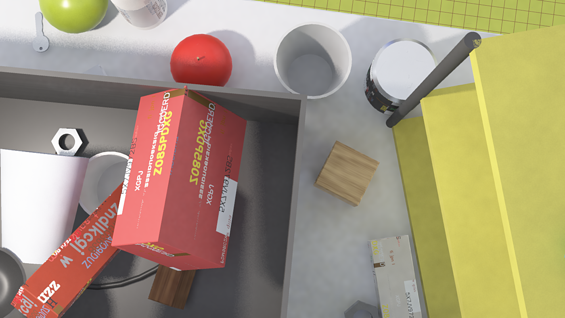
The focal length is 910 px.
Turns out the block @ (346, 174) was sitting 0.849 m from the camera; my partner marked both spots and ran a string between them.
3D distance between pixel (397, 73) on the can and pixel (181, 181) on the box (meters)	0.233
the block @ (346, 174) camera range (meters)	0.849
